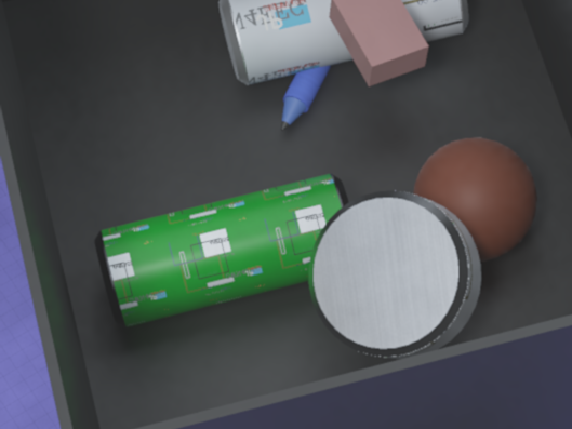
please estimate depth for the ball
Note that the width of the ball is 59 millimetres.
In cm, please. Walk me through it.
Real span = 5.9 cm (given)
Opposite edges: (439, 148), (525, 234)
Span in pixels = sqrt((525 - 439)^2 + (234 - 148)^2) = 122 px
Focal length ≈ 2280 px
Depth = focal length * real span / span in pixels = 2280 * 5.9 / 122 = 110.3 cm
